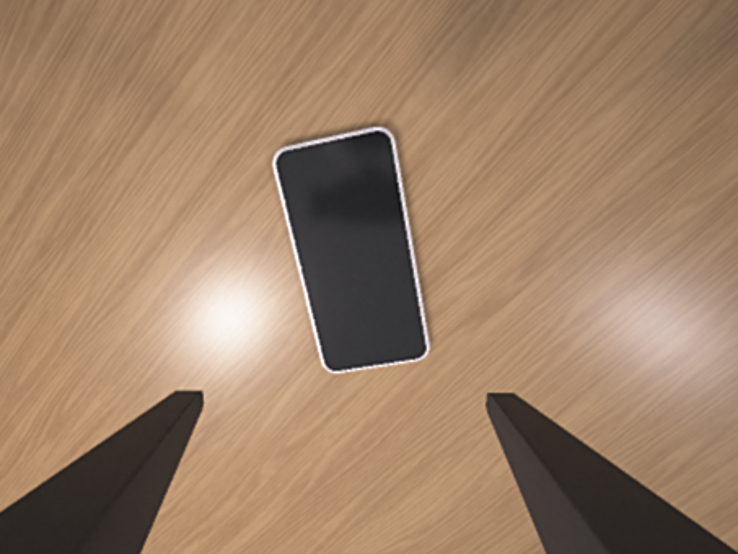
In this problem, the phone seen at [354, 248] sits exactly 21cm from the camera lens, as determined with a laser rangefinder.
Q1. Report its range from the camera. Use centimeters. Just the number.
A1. 21

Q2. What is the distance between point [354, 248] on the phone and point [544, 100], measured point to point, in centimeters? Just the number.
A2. 11

